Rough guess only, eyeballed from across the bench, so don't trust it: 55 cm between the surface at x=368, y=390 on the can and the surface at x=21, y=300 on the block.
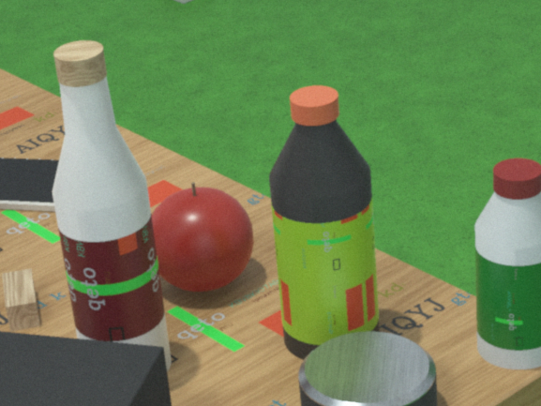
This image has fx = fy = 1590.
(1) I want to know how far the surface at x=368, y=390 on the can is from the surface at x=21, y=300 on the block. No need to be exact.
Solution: 28 cm.
